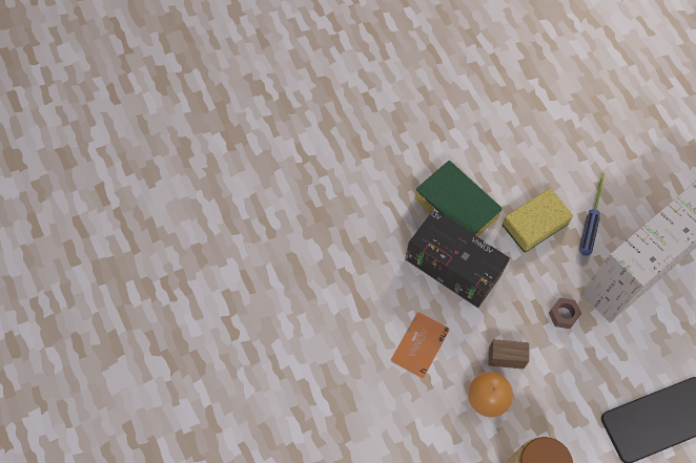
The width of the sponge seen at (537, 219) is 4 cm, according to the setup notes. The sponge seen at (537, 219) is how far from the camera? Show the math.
Physical size = 4.0 cm (your figure)
Edges: (525, 202), (548, 236)
Size in the image = √((548 − 525)² + (236 − 202)²) = 41 px
Focal length ≈ 950 px
Distance = focal length × physical size / size in the image = 950 × 4.0 / 41 = 92.7 cm
